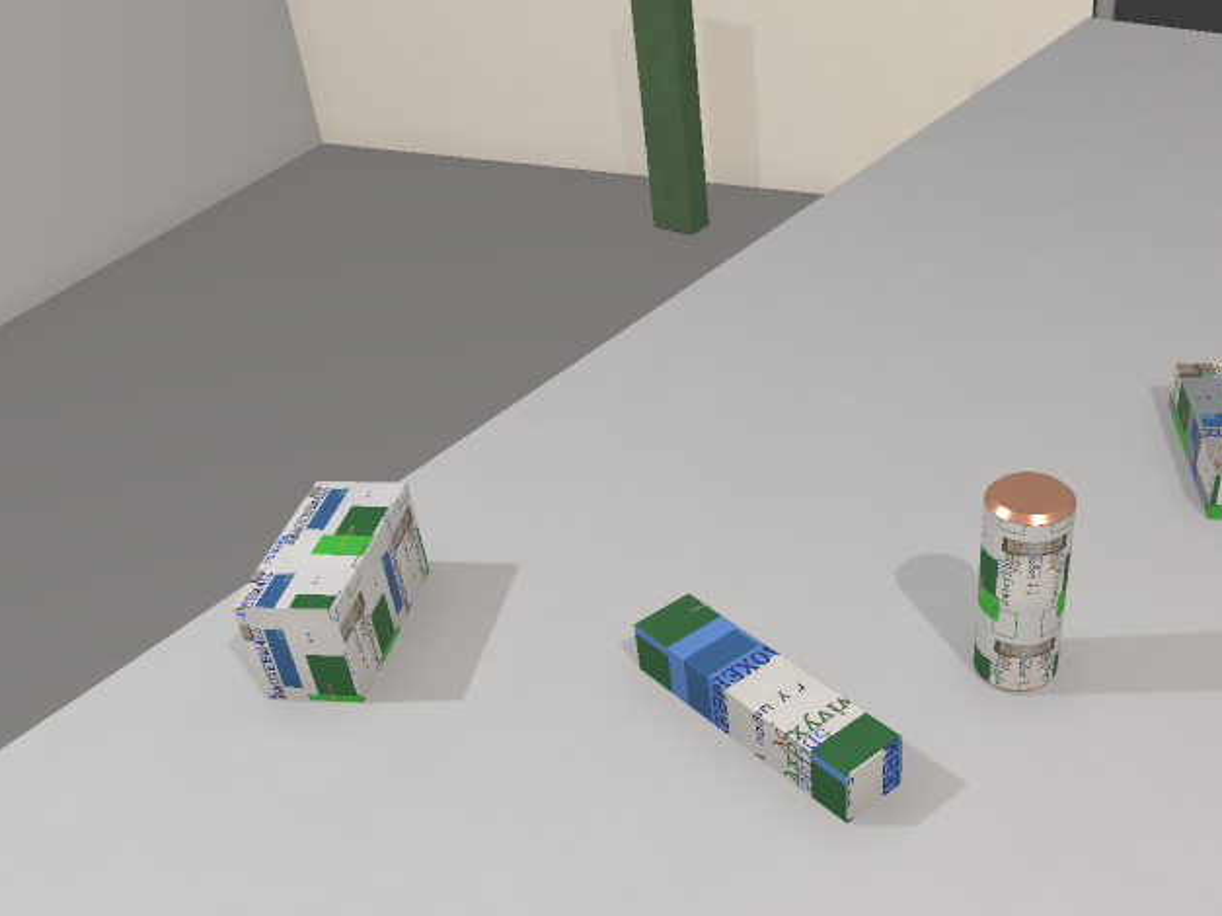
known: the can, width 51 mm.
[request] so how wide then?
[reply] 51 mm
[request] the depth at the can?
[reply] around 771 mm
